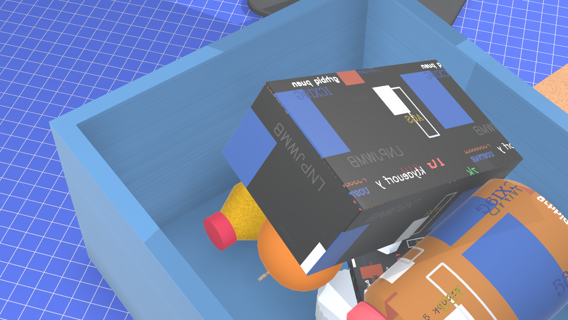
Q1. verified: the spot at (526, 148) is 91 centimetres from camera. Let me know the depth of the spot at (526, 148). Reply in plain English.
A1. Based on your figure, 91 centimetres.

